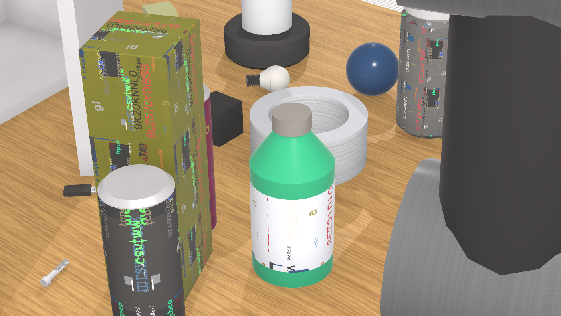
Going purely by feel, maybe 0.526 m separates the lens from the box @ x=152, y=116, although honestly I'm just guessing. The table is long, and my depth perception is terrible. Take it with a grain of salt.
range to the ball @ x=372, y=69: 1.048 m
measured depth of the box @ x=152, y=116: 0.713 m
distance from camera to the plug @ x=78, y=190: 0.924 m
